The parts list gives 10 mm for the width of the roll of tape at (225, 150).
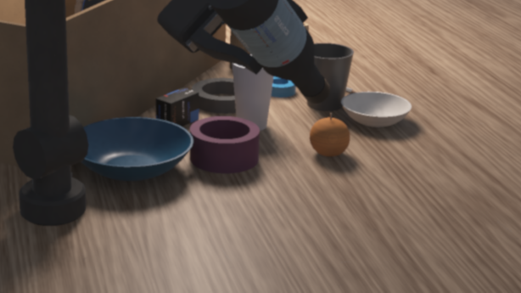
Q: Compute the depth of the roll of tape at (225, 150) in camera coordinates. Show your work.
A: 10 mm can't be right, so I'll go by the picture.
True size ≈ 9.8 cm
Edge pixels: (193, 144), (259, 144)
Size in the image = 259 - 193 = 66 px
Focal length ≈ 990 px
Depth = focal length · true size / size in the image = 990 · 9.8 / 66 = 147.0 cm
